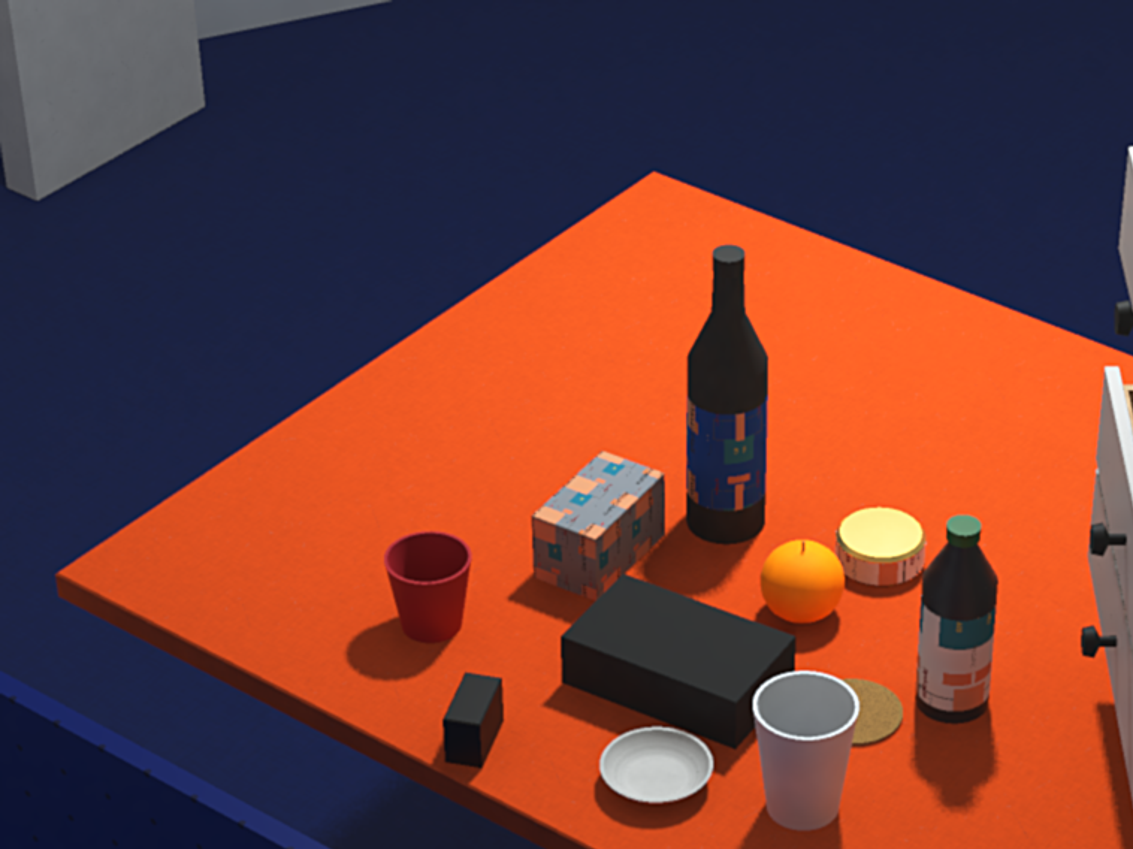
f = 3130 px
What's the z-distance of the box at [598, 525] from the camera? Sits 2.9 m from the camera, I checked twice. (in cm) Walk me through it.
Depth = 290.0 cm (as stated)
So the depth is 290.0 cm.
